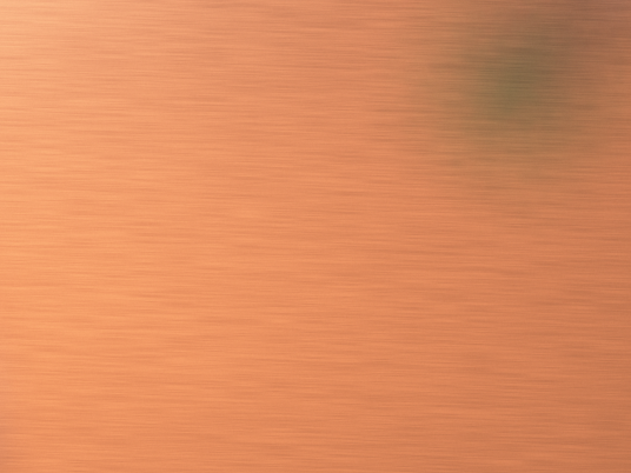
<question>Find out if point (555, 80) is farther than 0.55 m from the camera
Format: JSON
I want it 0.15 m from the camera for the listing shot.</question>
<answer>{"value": true}</answer>
